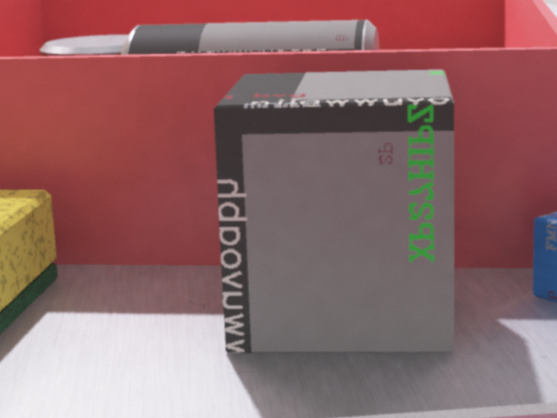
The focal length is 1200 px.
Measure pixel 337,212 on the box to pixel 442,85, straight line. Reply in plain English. 5.1 centimeters
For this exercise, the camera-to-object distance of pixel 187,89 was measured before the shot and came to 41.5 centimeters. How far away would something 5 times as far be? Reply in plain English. That would be 207.5 centimeters.
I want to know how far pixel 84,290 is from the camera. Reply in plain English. 40.6 centimeters from the camera.
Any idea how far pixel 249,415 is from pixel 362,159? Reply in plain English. It comes to 7.6 centimeters.
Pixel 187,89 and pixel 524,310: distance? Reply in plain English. Straight line: 13.7 centimeters.
